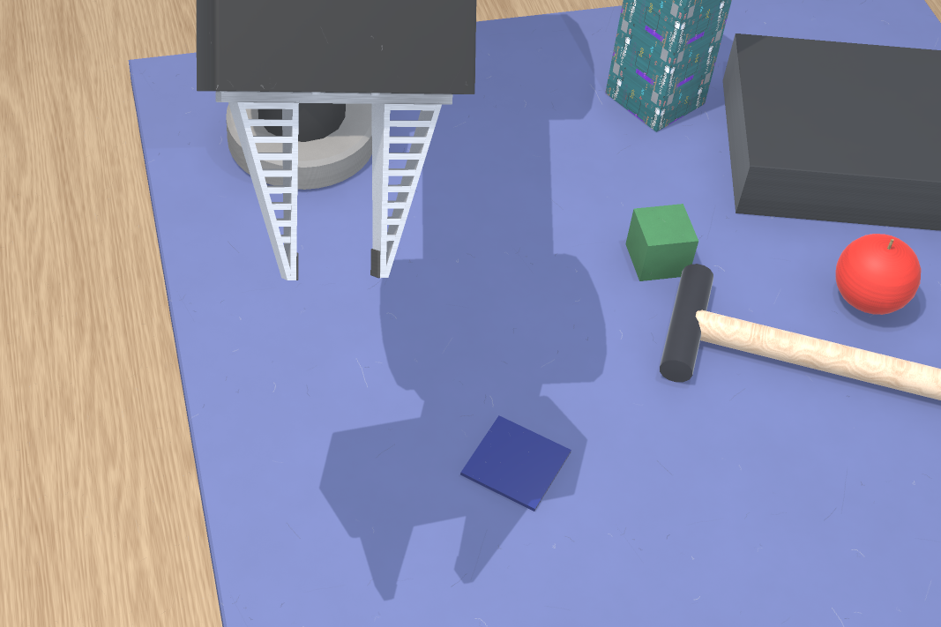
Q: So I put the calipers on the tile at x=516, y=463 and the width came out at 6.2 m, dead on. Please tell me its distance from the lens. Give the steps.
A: 6.2 m can't be right, so I'll go by the picture.
Real size: about 6.2 cm
Edge pixels: (480, 444), (552, 480)
Size in the image = sqrt((552 - 480)^2 + (480 - 444)^2) = 80 px
Focal length: about 1510 px
Distance from the camera = focal length * real size / size in the image = 1510 * 6.2 / 80 = 117.0 cm
